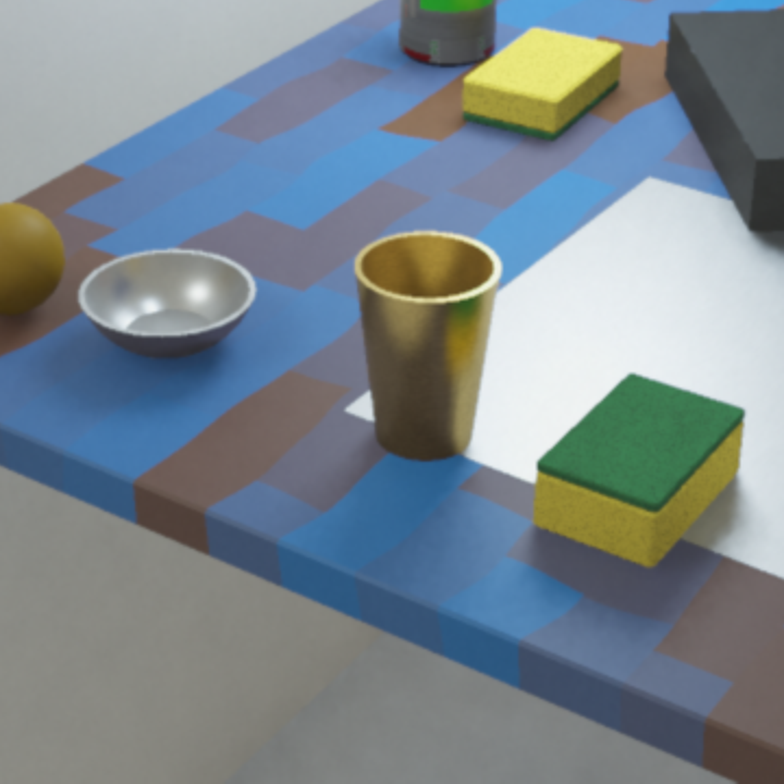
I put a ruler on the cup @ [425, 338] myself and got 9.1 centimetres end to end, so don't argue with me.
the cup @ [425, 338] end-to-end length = 9.1 centimetres
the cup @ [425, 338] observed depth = 80 centimetres
